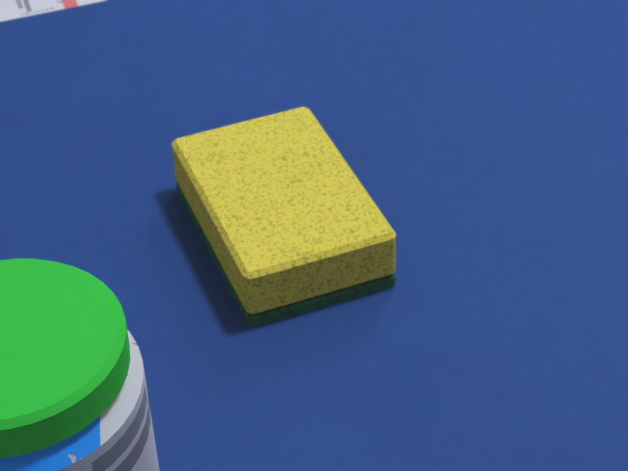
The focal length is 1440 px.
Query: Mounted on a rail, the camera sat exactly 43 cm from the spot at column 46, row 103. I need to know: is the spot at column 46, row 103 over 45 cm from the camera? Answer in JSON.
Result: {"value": false}
